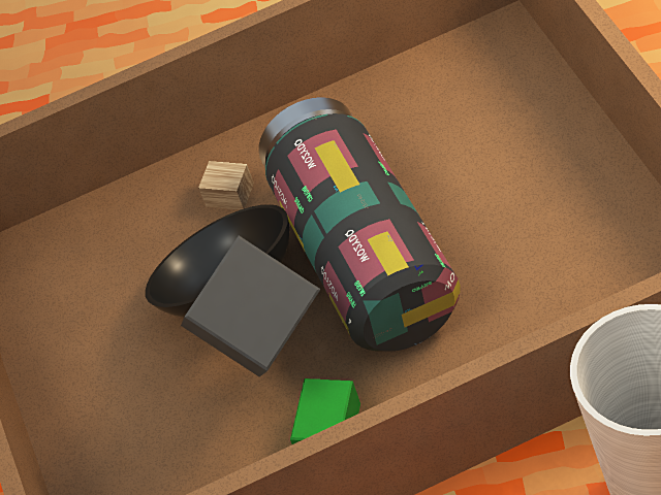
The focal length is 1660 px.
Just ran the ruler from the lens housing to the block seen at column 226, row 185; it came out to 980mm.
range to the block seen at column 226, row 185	980mm
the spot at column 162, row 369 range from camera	929mm
